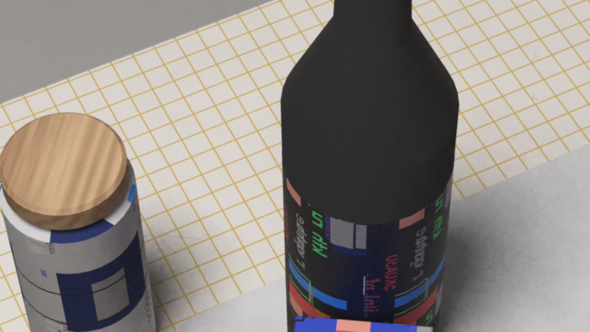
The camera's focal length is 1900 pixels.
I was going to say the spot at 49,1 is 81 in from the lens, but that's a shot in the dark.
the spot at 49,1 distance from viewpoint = 91 in
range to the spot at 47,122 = 33.2 in
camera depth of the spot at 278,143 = 40.4 in
